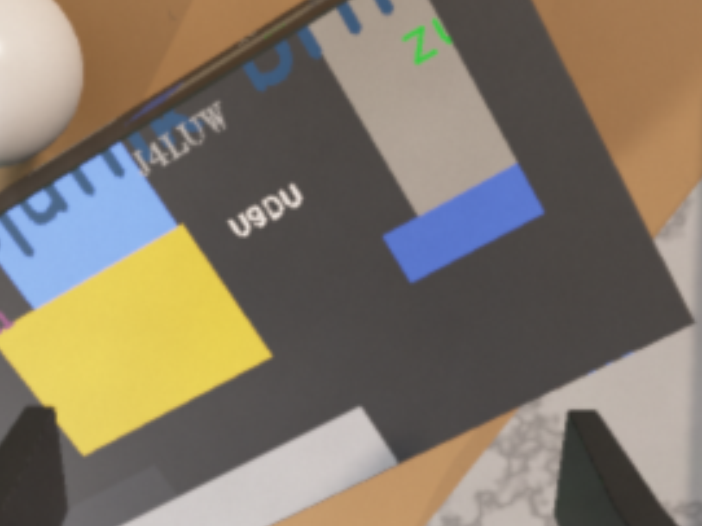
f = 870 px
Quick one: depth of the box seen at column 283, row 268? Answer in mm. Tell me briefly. Measured from the camera, the box seen at column 283, row 268 is 187 millimetres away.
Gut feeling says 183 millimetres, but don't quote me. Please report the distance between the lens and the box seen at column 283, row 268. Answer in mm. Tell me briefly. The box seen at column 283, row 268 is at a depth of 187 millimetres.
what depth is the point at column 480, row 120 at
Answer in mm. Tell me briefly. The z-distance from the camera to the point at column 480, row 120 is 175 millimetres.
